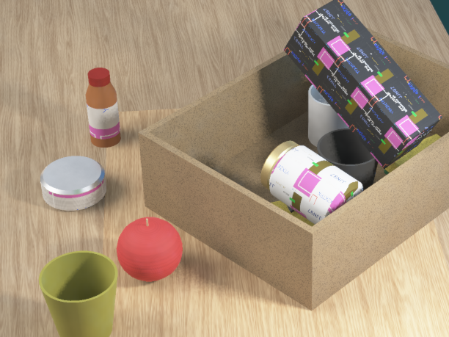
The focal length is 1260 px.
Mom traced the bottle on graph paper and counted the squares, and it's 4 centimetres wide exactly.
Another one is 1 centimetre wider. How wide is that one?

It works out to 5 centimetres.

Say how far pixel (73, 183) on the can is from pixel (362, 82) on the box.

39 centimetres

